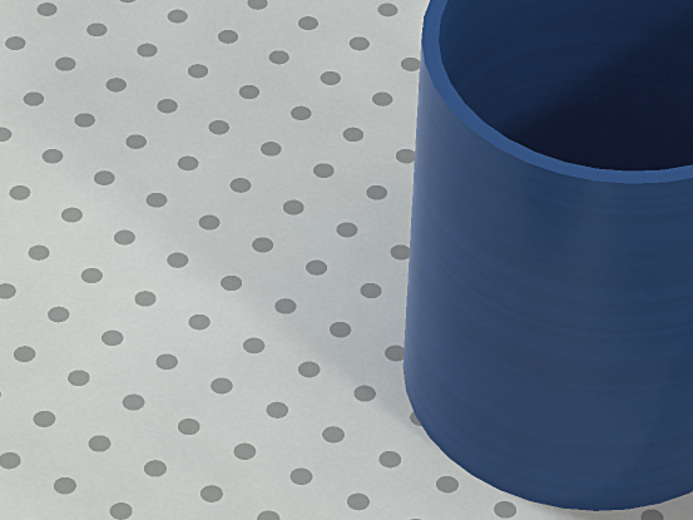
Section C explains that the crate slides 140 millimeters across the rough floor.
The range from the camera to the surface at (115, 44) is 838 millimeters.
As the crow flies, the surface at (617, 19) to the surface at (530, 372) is 71 millimeters.
